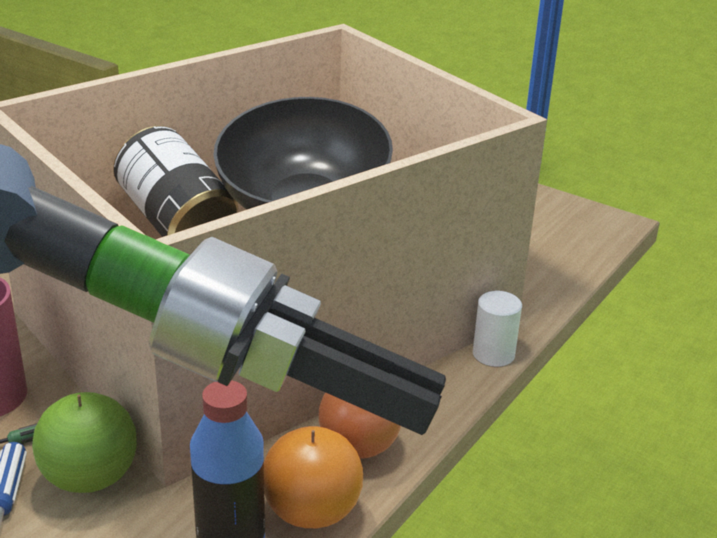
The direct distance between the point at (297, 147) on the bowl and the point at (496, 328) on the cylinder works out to 26 centimetres.
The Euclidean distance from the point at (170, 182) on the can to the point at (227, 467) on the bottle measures 32 centimetres.
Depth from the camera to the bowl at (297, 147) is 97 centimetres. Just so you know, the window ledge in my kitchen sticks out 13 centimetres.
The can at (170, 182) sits 89 centimetres from the camera.
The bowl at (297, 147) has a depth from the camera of 97 centimetres.
